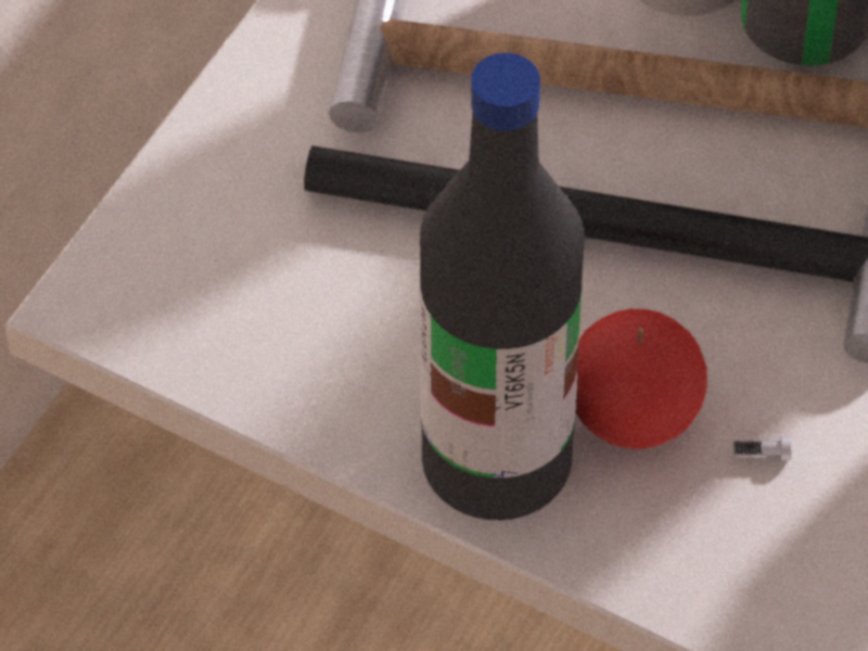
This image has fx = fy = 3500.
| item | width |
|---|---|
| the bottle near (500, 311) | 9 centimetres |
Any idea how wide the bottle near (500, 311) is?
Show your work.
Real span ≈ 9.0 cm, as given
There's nothing to calculate: the width is 9.0 cm.
